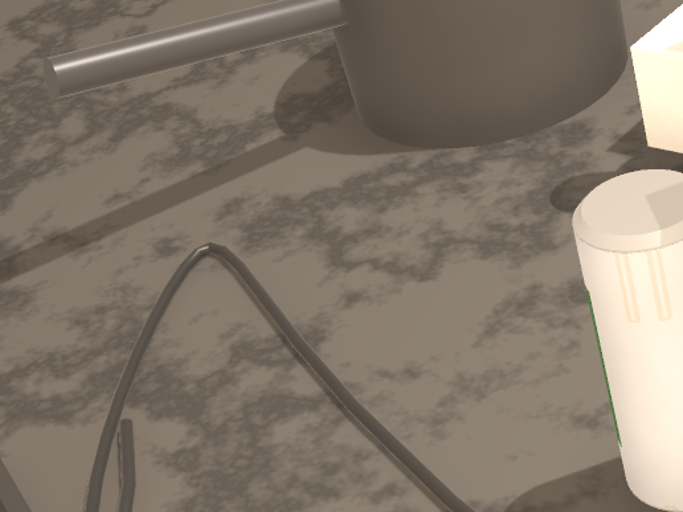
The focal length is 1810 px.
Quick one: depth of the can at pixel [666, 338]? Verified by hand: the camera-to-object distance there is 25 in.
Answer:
25 in
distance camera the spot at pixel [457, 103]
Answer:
37.4 in
